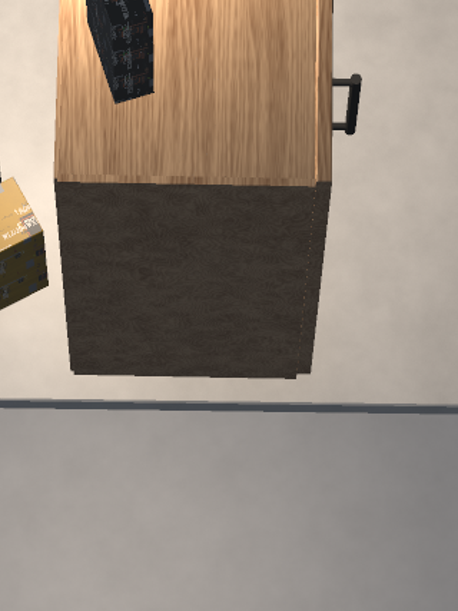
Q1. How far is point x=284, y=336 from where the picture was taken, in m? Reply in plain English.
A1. I'd say 3.65 metres.

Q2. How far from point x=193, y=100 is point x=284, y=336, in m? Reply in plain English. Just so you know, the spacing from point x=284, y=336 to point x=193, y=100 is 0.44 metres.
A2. It comes to 0.44 metres.

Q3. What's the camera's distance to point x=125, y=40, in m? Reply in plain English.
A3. Depth: 3.14 metres.

